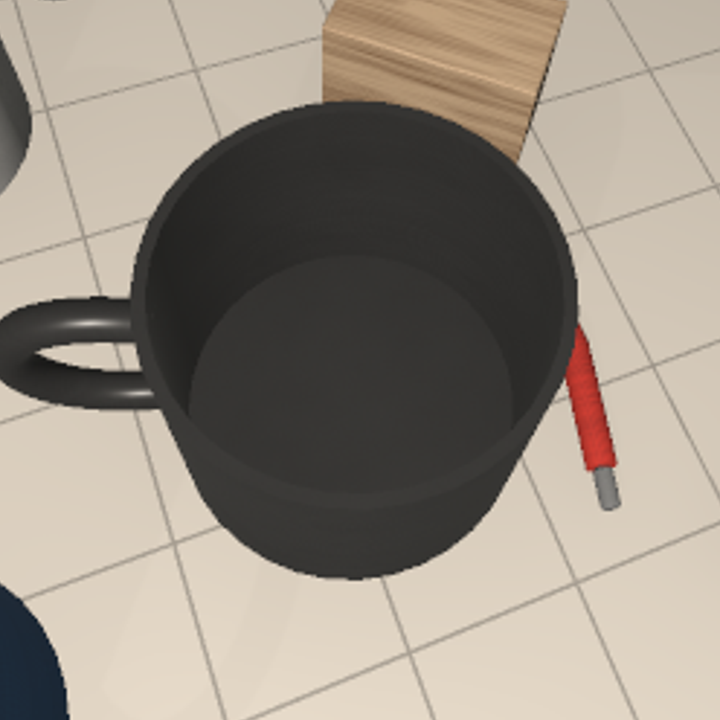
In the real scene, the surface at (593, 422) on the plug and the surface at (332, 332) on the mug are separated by 0.074 meters, point to point.
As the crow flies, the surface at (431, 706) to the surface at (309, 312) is 0.105 meters.
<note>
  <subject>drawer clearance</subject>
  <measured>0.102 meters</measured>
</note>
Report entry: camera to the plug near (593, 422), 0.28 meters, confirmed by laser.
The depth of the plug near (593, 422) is 0.28 meters.
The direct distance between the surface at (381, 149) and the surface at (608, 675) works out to 0.138 meters.
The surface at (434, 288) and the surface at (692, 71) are 0.117 meters apart.
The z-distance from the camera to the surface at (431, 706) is 0.264 meters.
